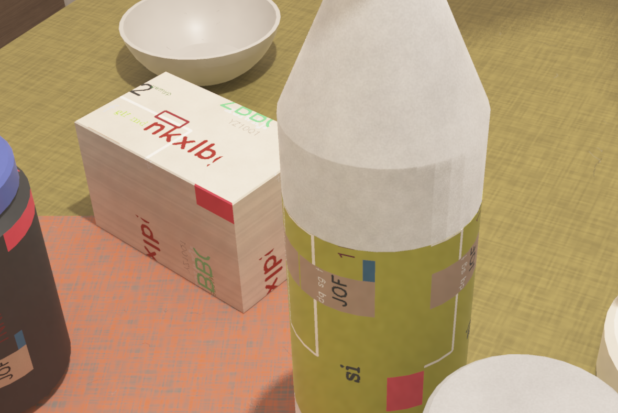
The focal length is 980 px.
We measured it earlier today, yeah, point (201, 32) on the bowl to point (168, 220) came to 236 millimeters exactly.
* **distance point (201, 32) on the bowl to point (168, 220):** 236 millimeters.
